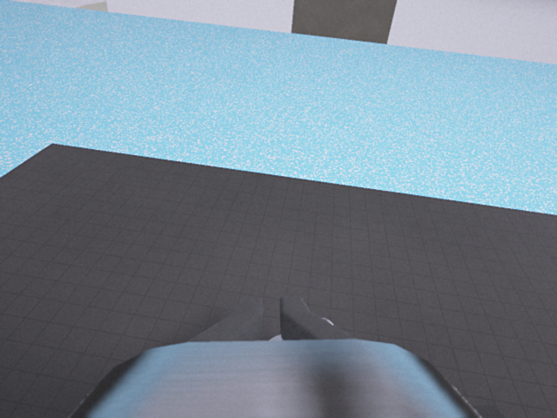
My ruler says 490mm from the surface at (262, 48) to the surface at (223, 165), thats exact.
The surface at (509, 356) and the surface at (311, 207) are 161mm apart.
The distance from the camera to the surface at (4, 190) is 282mm.
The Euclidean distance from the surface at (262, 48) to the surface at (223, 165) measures 490mm.
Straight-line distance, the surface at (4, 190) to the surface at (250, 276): 207mm.
